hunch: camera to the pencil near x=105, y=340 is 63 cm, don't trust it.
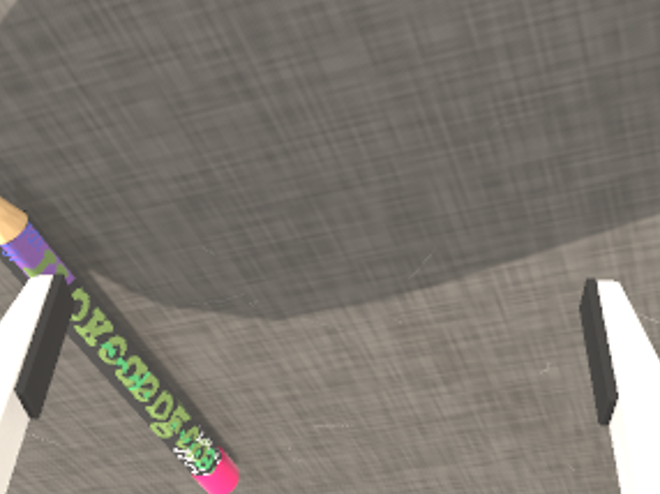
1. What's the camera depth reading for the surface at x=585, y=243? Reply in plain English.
Somewhere near 17 cm.
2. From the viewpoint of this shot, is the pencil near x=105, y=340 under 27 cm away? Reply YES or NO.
YES
